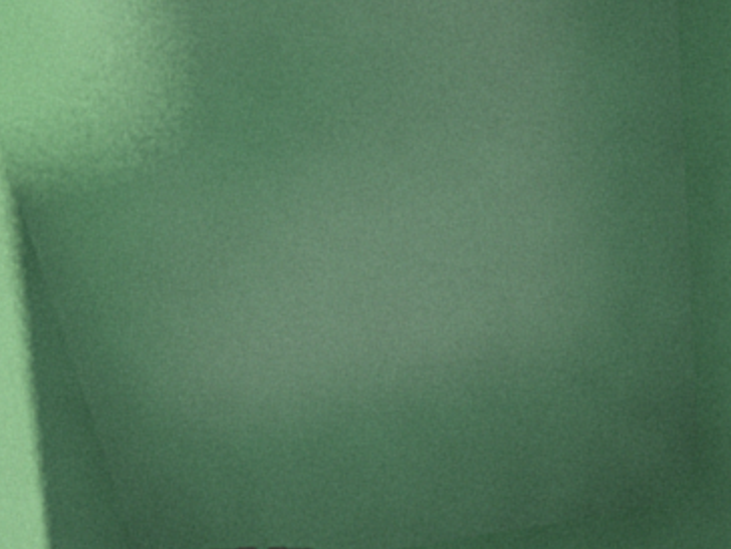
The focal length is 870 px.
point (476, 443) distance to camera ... 15.9cm.
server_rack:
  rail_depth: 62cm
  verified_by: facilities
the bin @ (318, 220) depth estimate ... 14cm.
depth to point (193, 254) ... 14cm.
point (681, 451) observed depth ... 16.3cm.
